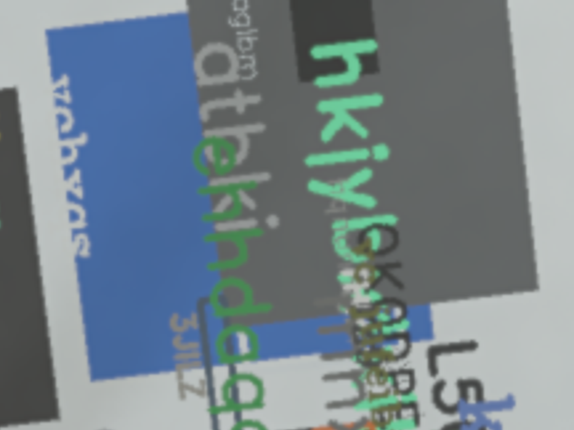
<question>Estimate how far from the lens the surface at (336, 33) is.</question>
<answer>It's about 12.7 centimetres away.</answer>
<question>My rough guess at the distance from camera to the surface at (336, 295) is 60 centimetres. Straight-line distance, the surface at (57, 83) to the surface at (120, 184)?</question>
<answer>Straight line: 1.6 centimetres.</answer>
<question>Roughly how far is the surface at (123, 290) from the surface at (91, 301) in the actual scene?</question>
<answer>0.5 centimetres</answer>
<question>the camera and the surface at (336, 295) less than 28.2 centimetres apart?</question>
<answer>yes</answer>
